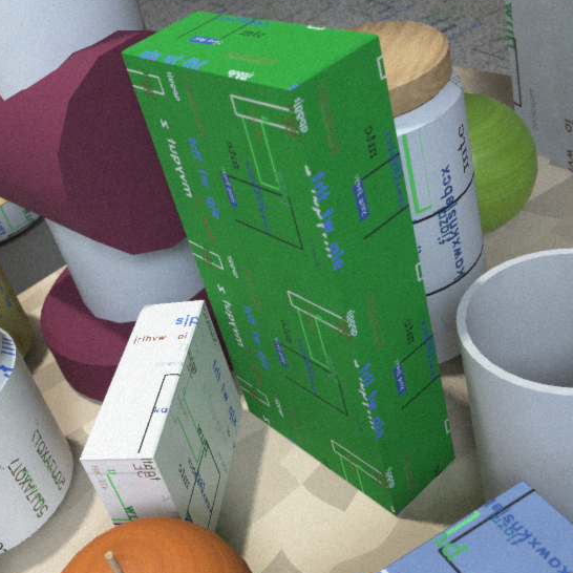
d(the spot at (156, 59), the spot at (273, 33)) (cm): 4
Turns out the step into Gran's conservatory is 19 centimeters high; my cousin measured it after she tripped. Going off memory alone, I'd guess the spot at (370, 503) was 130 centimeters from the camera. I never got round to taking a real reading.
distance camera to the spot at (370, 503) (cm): 34
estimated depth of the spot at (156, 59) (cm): 27
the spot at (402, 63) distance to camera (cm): 32
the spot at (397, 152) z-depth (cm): 26
